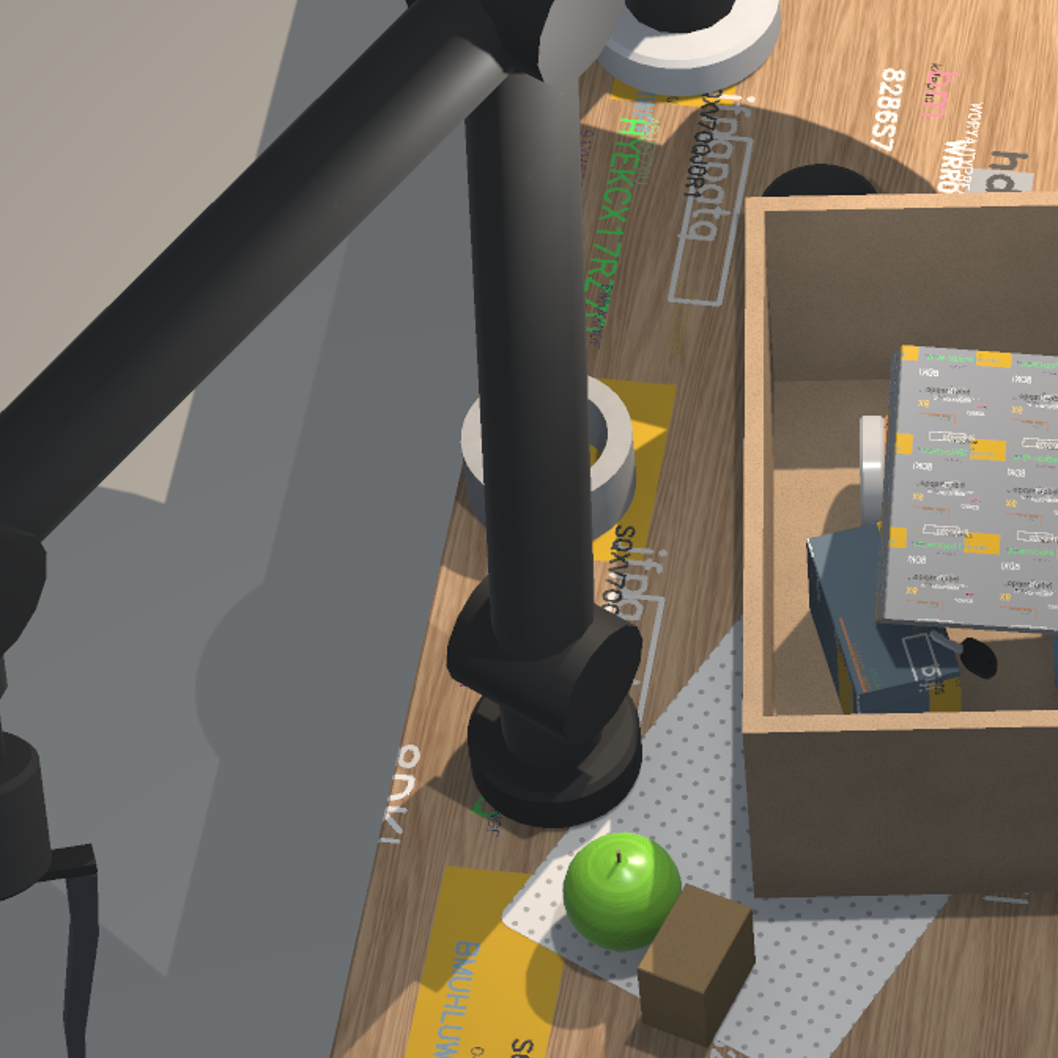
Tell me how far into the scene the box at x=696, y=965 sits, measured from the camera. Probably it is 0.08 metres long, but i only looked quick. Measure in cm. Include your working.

Real size ~ 8.5 cm
Endpoints: (661, 1028), (732, 901)
Apparent size = sqrt((732 - 661)**2 + (1028 - 901)**2) = 145 px
Focal length ~ 5680 px
Depth = focal length * real size / apparent size = 5680 * 8.5 / 145 = 333.0 cm
